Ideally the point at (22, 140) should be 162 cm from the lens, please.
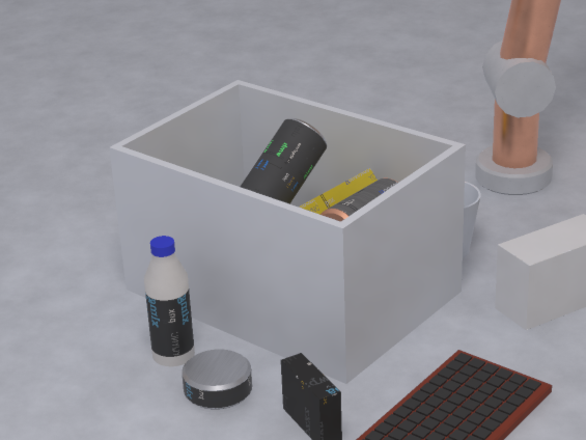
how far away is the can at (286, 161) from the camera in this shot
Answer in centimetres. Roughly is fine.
~173 cm
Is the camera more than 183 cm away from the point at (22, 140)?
yes
